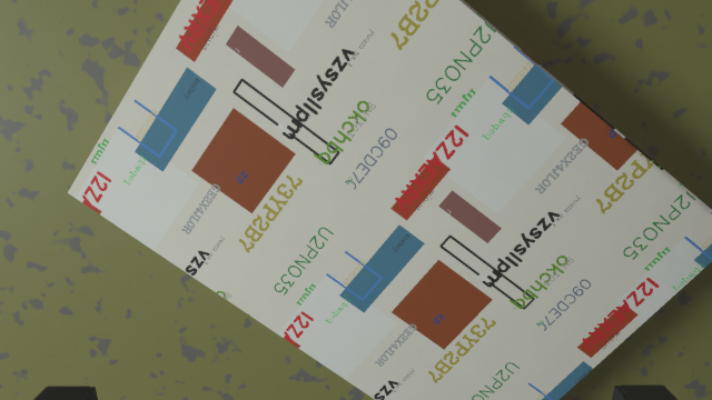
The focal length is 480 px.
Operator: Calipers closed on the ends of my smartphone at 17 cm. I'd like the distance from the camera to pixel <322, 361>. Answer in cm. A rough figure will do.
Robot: 23
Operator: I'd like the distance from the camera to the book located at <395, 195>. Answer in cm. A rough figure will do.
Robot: 20
